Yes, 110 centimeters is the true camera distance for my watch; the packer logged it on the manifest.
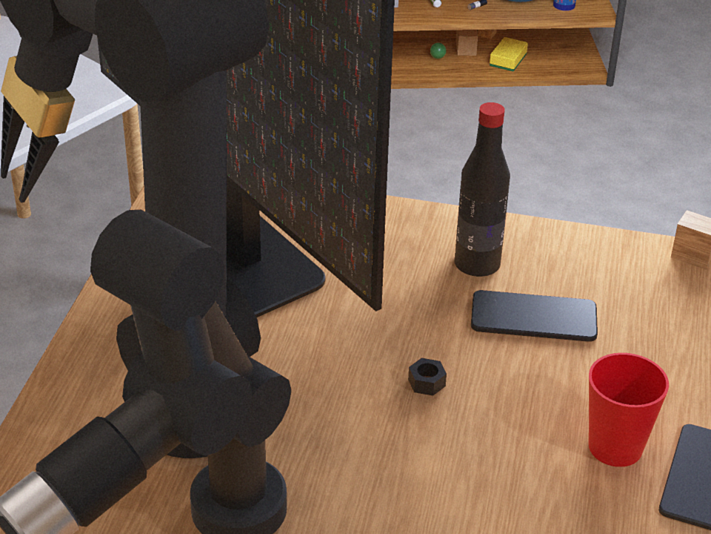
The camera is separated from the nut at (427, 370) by 160.3 centimeters.
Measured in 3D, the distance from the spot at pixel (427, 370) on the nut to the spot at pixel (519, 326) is 14.1 centimeters.
